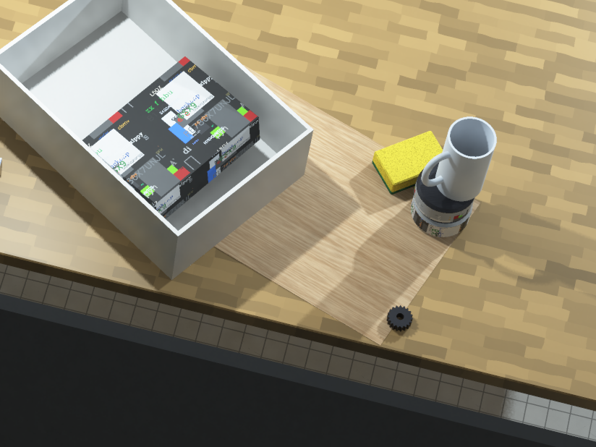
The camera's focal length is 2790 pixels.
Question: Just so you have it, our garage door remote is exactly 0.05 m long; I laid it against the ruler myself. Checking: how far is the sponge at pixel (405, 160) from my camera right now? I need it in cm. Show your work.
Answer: Physical span ≈ 9.9 cm
Endpoints: (379, 174), (442, 150)
Span in pixels = √((442 − 379)² + (174 − 150)²) = 67 px
Depth = focal length × physical span ÷ span in pixels = 2790 × 9.9 ÷ 67 = 412.3 cm
